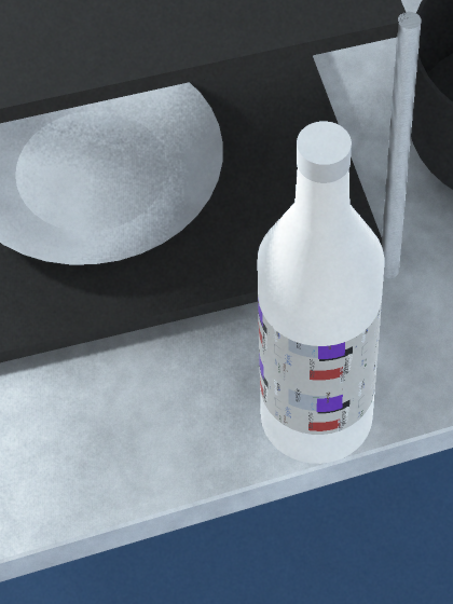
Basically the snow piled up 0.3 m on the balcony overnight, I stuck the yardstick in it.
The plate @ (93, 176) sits 1.368 m from the camera.
